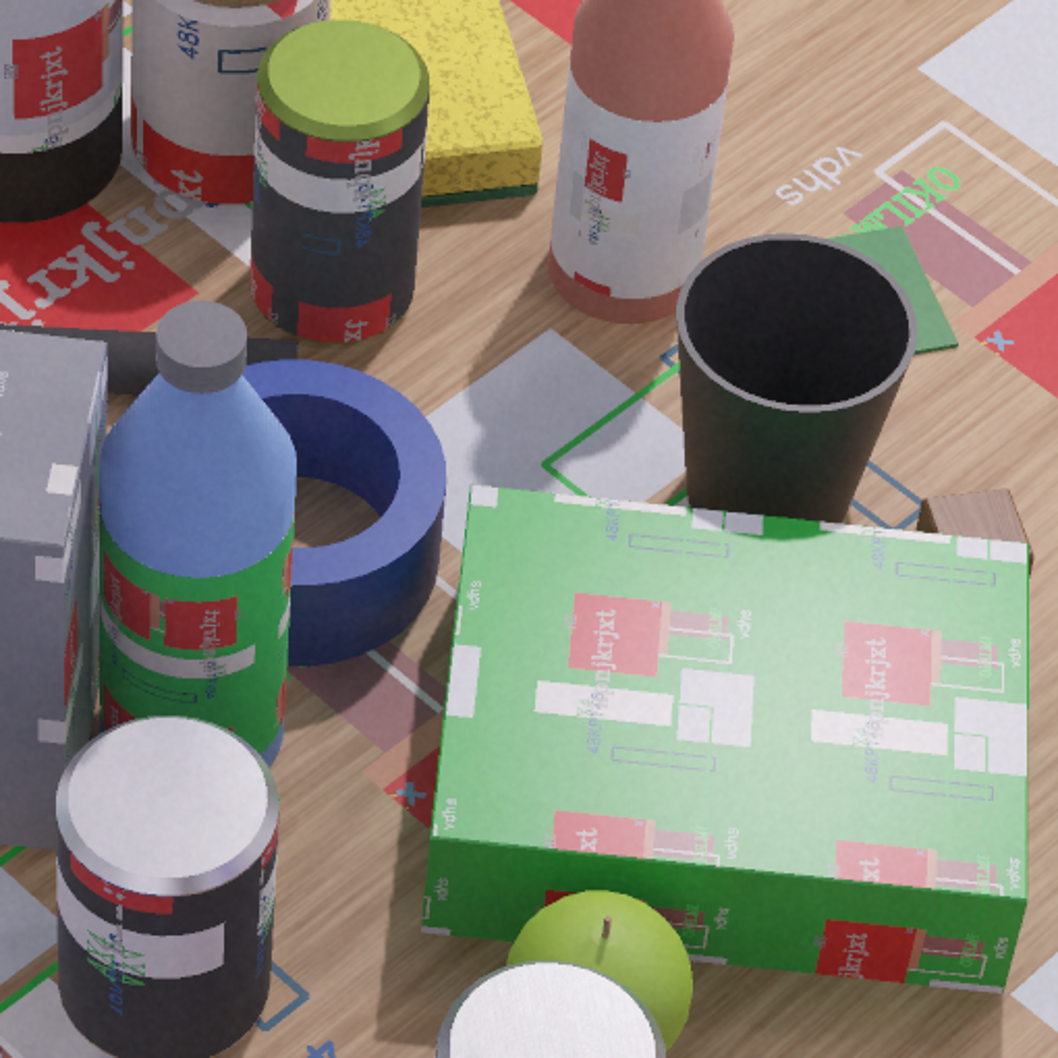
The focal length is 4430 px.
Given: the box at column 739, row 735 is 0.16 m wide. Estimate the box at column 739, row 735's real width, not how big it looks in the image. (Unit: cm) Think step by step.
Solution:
Physical span: about 16.0 cm (your figure)
Answer: 16.0 cm
